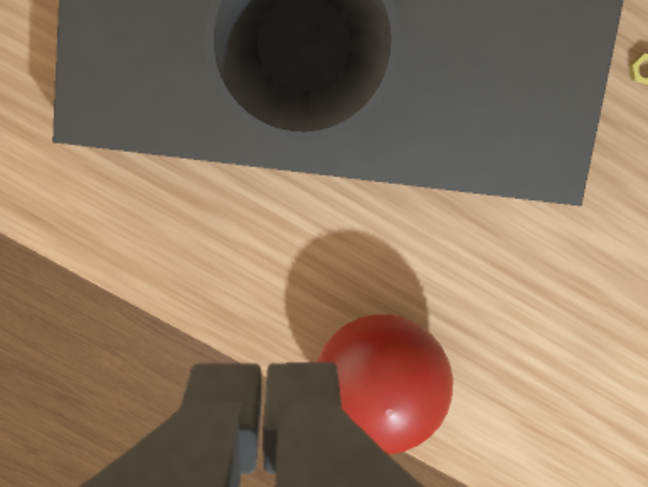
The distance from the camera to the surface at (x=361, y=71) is 329 mm.
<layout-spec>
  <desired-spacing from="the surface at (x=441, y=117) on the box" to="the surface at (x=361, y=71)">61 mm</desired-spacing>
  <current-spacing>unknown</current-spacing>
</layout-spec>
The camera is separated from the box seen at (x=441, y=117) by 378 mm.
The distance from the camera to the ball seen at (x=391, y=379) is 373 mm.
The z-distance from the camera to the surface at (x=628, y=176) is 419 mm.
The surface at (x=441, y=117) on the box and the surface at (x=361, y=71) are 63 mm apart.
